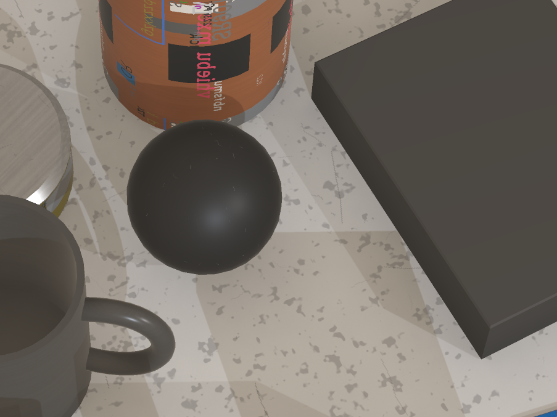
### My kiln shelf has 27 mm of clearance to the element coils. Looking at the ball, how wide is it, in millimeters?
65 mm.

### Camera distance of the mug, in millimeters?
962 mm.

